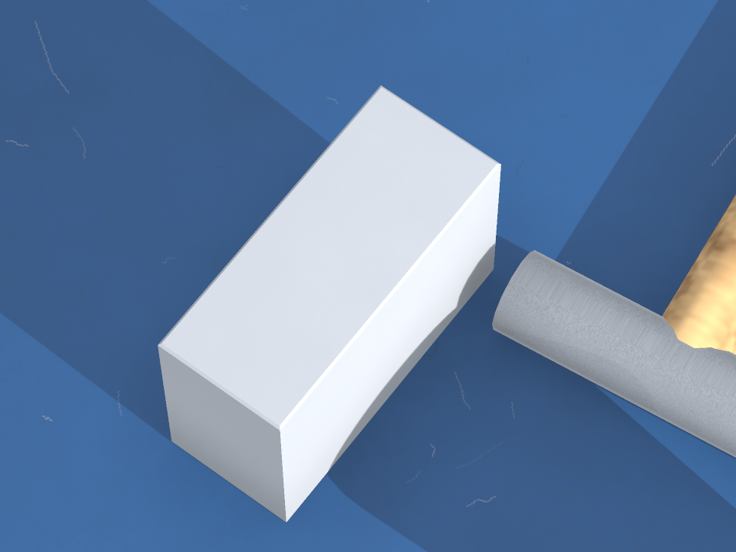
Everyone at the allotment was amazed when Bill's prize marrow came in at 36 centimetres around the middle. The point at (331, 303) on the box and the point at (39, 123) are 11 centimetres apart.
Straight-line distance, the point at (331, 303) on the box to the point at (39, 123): 11 centimetres.
